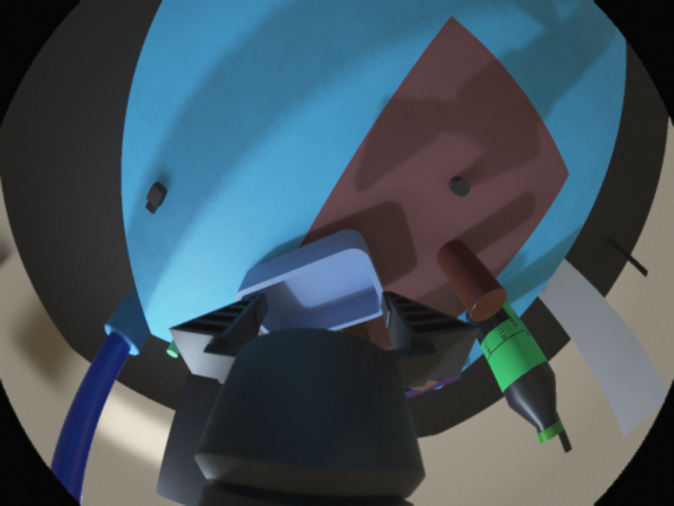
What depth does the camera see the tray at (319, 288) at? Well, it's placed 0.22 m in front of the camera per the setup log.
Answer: 0.22 m.
